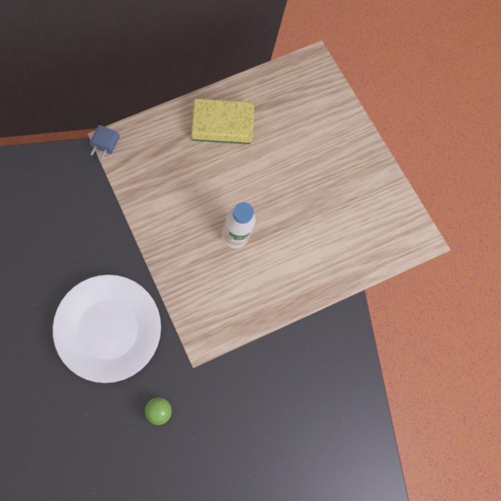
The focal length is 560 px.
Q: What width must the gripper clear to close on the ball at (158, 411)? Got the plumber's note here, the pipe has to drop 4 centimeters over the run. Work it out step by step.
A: Depth ≈ 82.6 cm
Endpoints: (145, 411), (171, 411)
Size in the image = 171 − 145 = 26 px
Physical size = depth × size in the image ÷ focal length = 82.6 × 26 ÷ 560 = 3.8 cm
